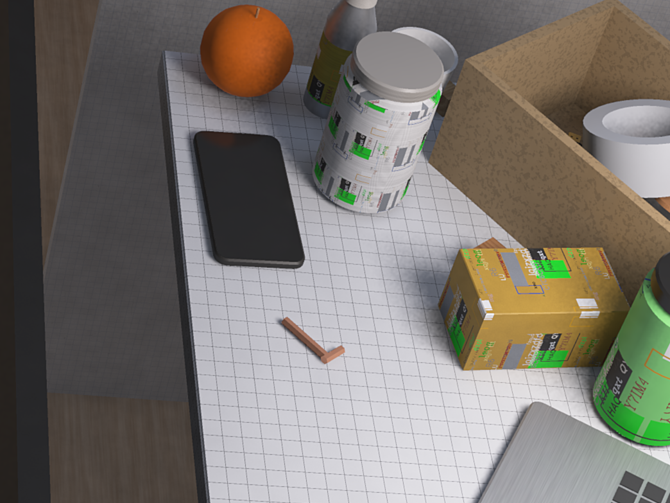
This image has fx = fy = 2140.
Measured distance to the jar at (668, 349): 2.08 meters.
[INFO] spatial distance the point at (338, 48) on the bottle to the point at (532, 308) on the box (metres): 0.4
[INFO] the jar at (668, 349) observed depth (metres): 2.08
